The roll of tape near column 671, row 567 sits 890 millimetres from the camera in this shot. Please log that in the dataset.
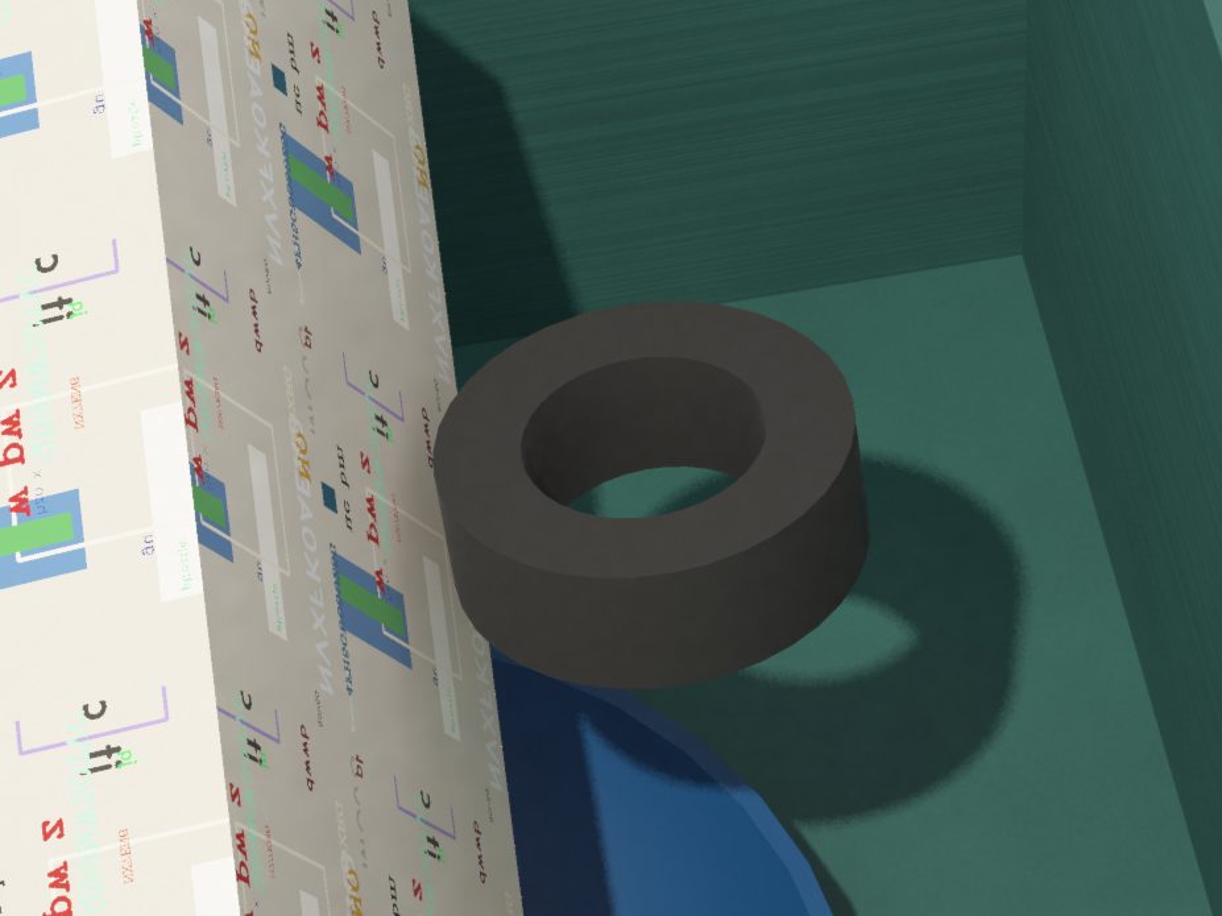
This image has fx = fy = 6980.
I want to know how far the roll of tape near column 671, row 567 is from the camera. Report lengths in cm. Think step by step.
Depth ≈ 89.0 cm (from the question)
So the depth is 89.0 cm.
